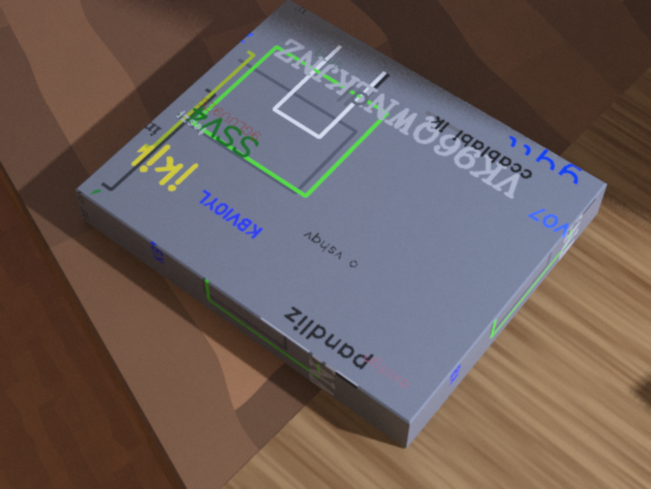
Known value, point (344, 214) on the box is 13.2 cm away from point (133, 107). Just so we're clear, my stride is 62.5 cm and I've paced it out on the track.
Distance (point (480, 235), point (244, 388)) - 12.1 cm
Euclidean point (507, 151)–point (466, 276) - 7 cm
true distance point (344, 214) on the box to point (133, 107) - 13.2 cm
